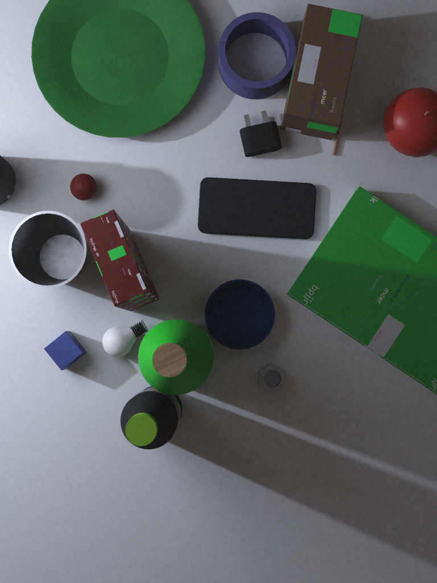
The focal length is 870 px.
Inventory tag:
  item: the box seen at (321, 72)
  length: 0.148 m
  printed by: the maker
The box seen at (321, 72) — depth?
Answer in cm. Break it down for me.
Actual size ≈ 14.8 cm (as stated)
Endpoints: (308, 135), (334, 9)
Size in pixels = √((334 − 308)² + (135 − 9)²) = 129 px
Depth = focal length × actual size ÷ size in pixels = 870 × 14.8 ÷ 129 = 99.8 cm
